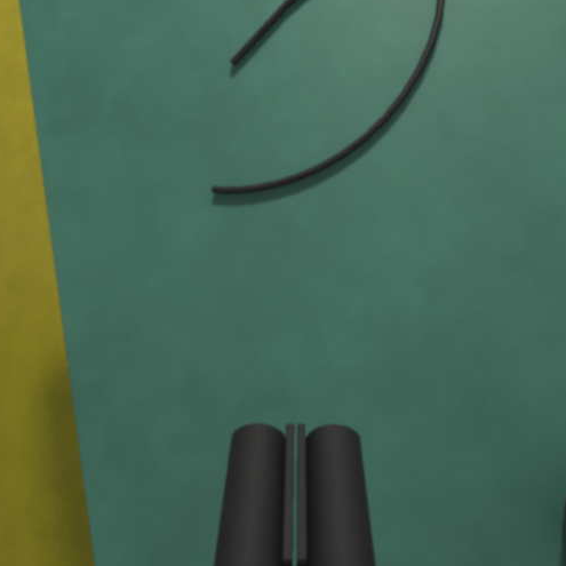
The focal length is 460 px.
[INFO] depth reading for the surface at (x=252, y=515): 8.3 cm
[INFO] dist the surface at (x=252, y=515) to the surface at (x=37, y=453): 116.7 cm
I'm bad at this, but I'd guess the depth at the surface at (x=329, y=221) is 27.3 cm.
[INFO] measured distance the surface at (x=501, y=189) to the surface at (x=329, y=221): 10 cm
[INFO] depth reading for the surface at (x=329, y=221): 27.9 cm
